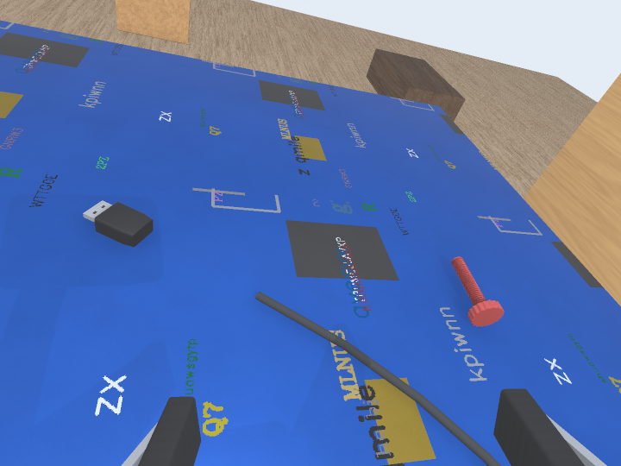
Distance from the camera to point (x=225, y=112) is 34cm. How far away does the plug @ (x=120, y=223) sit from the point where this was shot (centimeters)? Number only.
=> 20
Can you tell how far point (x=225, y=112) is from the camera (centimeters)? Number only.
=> 34
